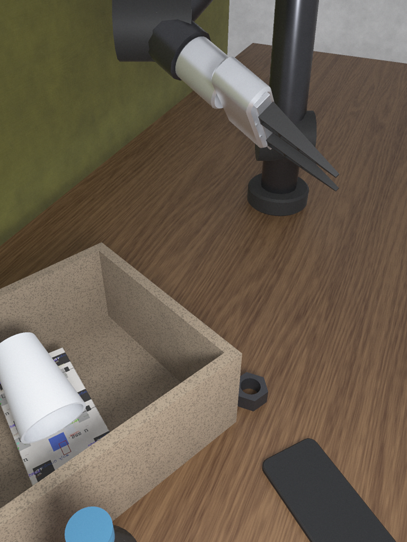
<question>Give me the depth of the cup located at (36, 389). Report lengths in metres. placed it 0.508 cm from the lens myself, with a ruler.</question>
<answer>I think there's been a mix-up: it looks like 0.508 m, not 0.508 cm.</answer>
